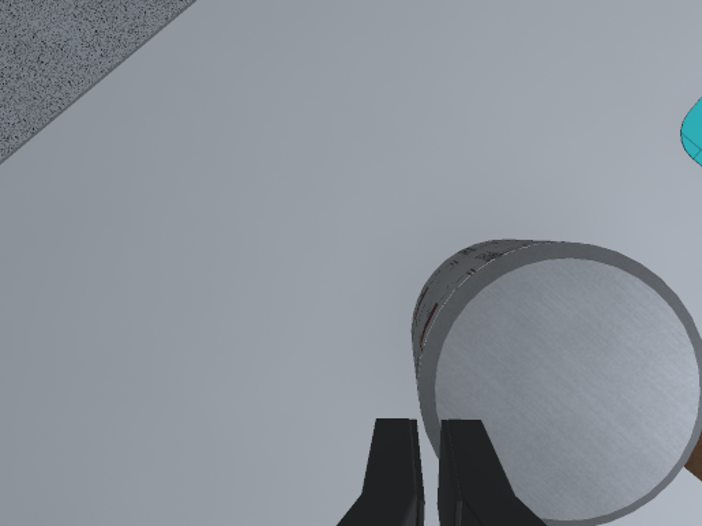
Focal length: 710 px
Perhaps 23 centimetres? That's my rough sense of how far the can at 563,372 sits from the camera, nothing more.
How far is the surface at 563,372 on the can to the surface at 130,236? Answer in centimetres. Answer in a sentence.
The 3D distance between the surface at 563,372 on the can and the surface at 130,236 comes to 18.9 centimetres.

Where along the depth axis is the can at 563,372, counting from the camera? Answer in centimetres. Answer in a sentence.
Measured from the camera, the can at 563,372 is 17.5 centimetres away.

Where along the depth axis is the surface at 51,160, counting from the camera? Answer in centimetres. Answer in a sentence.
The camera sees the surface at 51,160 at a depth of 29.4 centimetres.

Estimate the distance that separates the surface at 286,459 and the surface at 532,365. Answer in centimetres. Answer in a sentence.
The straight-line distance between the surface at 286,459 and the surface at 532,365 is 14.8 centimetres.

